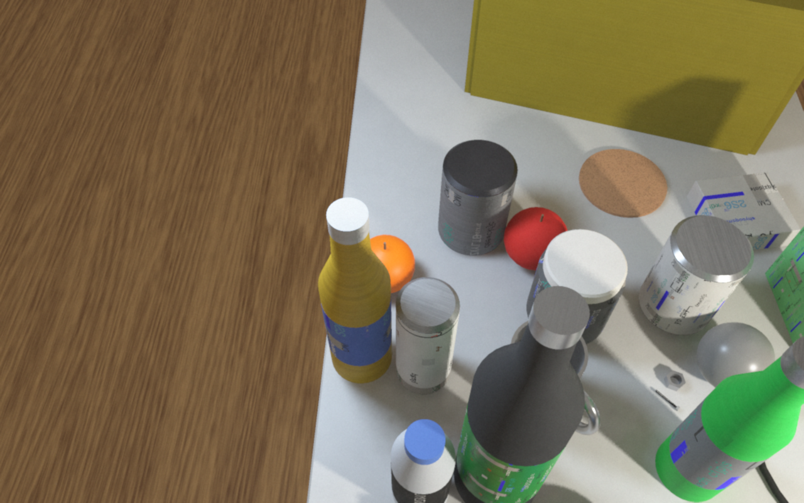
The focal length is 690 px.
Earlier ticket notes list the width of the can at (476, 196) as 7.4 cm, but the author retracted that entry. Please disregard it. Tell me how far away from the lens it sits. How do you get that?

Physical span ≈ 7.1 cm
Edges: (440, 194), (511, 200)
Span in the image = sqrt((511 - 440)^2 + (200 - 194)^2) = 71 px
Distance = focal length * physical span / span in the image = 690 * 7.1 / 71 = 69.0 cm
